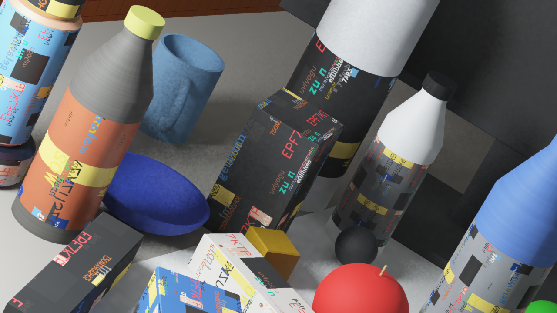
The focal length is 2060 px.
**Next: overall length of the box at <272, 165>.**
approx. 0.4 ft

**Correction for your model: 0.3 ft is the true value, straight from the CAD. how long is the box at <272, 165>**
0.3 ft

